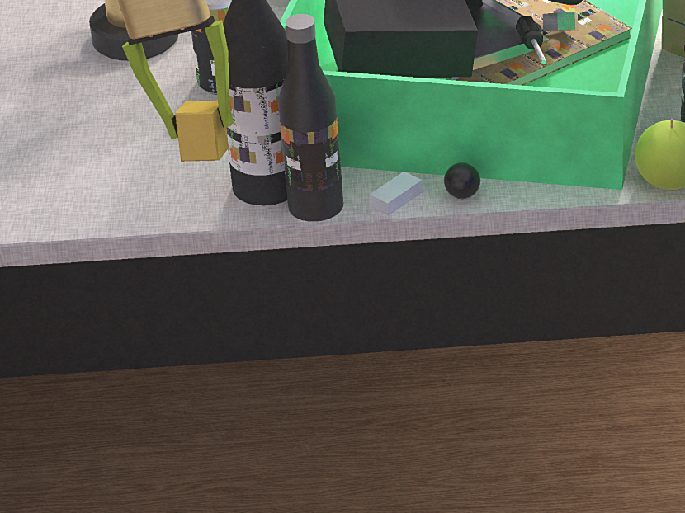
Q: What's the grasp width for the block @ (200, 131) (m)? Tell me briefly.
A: 0.05 meters wide.
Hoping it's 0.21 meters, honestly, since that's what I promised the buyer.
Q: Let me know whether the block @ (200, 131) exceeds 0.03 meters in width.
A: yes
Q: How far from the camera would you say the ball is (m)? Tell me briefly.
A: I'd estimate 2.37 meters.
